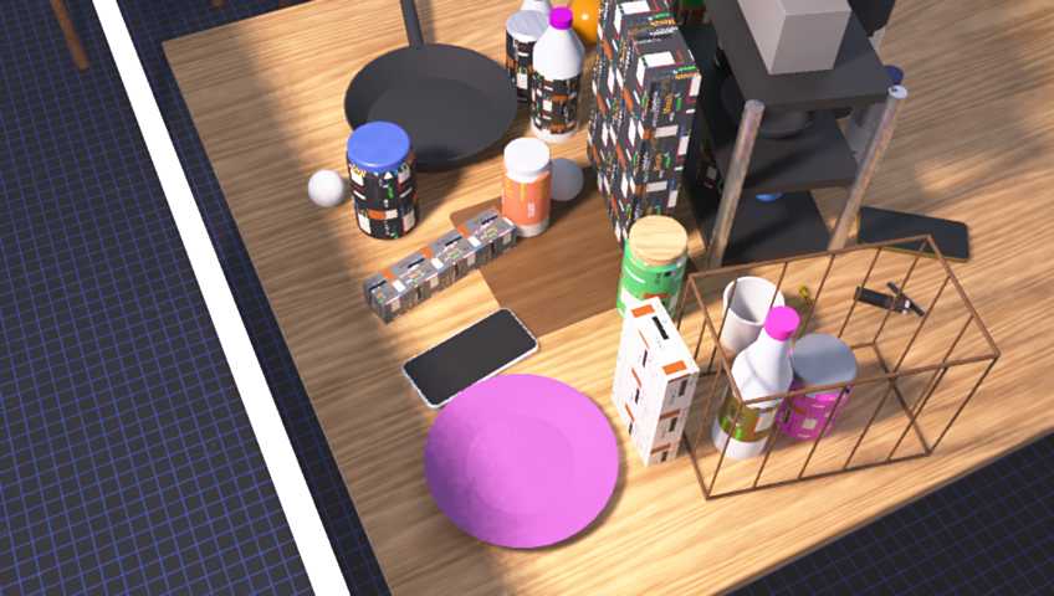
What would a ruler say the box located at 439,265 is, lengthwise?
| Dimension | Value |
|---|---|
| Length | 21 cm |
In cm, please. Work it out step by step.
True size = 21.0 cm (given)
No estimate is needed, so the answer is 21.0 cm.
